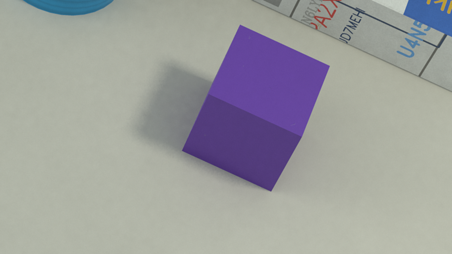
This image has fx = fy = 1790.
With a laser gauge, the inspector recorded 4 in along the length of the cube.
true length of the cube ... 4 in.
